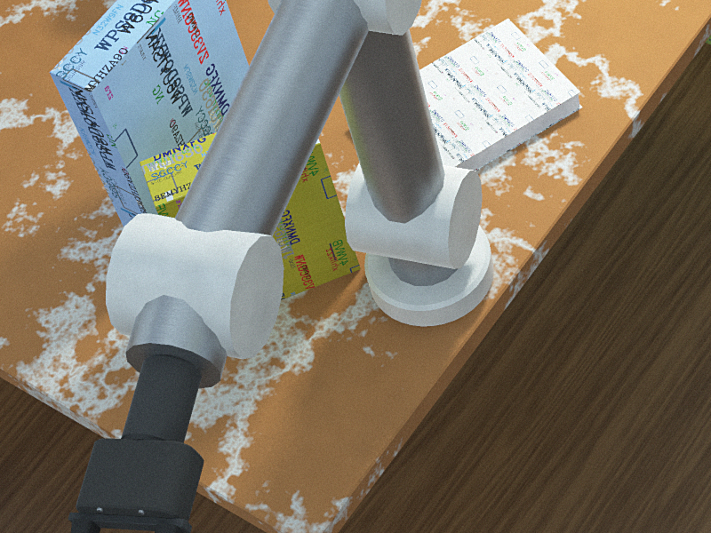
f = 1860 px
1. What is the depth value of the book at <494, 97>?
Approximately 6.4 feet
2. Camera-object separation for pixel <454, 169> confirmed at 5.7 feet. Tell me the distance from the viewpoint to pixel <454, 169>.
5.7 feet
